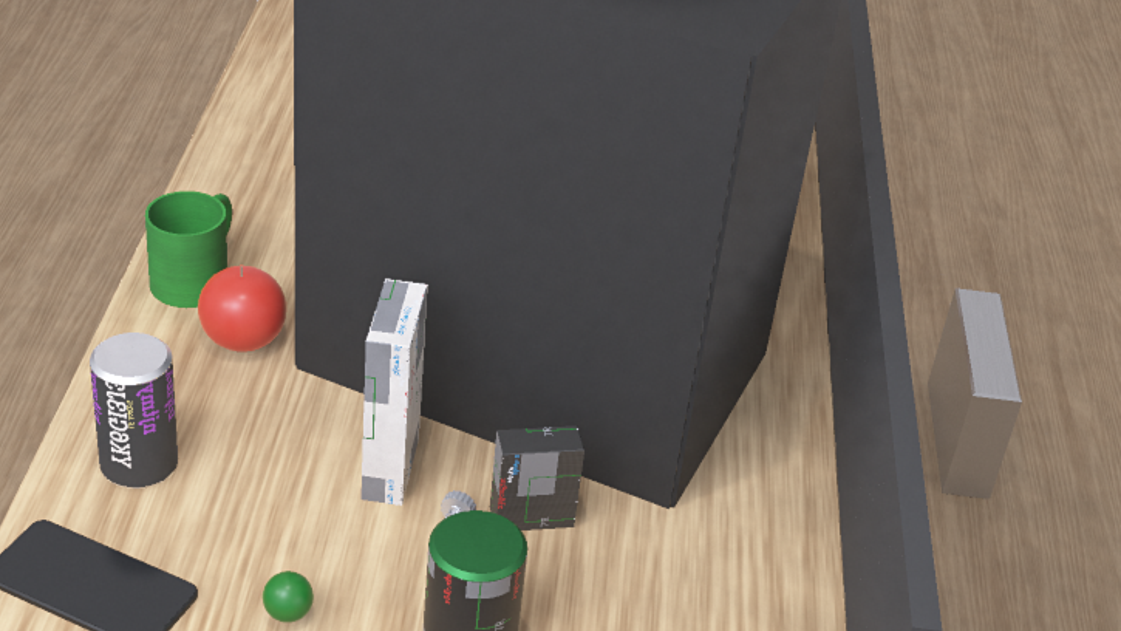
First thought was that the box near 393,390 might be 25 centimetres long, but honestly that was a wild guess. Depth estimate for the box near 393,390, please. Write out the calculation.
Physical size ≈ 19.0 cm
Opposite edges: (386, 501), (398, 280)
Size in the image = √((398 - 386)² + (501 - 280)²) = 221 px
Focal length ≈ 1730 px
Depth = focal length × physical size / size in the image = 1730 × 19.0 / 221 = 148.7 cm
